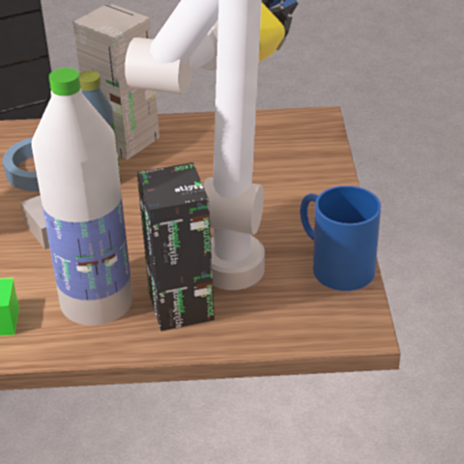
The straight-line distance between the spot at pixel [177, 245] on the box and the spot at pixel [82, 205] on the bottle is 11.1 cm.
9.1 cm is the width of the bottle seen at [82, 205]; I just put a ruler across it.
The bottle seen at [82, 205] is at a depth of 115.4 cm.
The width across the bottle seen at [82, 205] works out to 9.1 cm.
